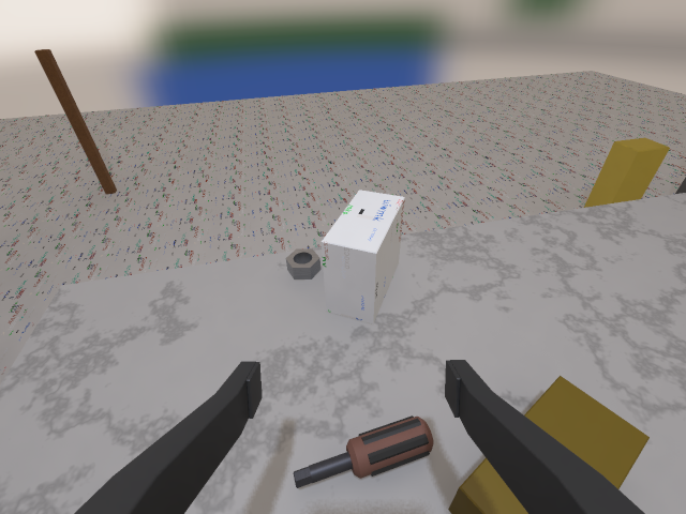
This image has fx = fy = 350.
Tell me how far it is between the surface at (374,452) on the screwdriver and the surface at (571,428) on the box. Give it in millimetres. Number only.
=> 119
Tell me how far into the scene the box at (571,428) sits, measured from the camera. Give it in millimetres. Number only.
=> 209
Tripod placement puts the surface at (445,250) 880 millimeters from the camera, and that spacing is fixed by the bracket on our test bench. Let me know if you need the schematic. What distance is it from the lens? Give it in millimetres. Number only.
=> 880
